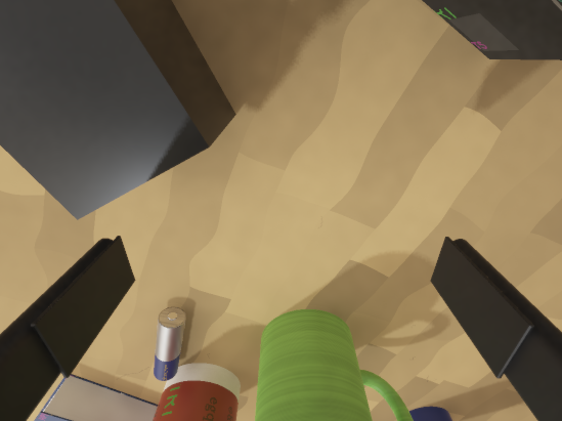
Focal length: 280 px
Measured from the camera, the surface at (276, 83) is 131 millimeters away.
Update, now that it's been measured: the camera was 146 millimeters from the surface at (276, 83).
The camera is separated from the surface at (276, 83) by 146 millimeters.
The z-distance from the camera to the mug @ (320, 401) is 160 millimeters.
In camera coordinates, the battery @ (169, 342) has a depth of 213 millimeters.
